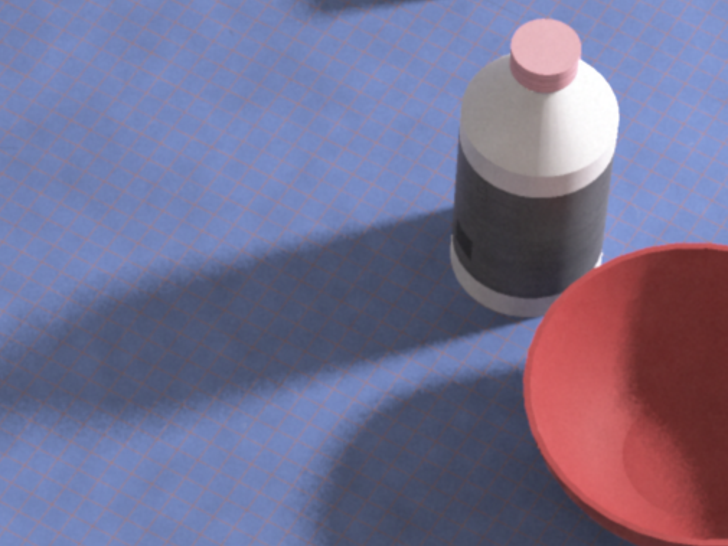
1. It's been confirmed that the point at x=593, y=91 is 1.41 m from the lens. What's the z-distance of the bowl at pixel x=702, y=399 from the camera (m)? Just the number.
1.45
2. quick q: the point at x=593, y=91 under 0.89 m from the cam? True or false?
false
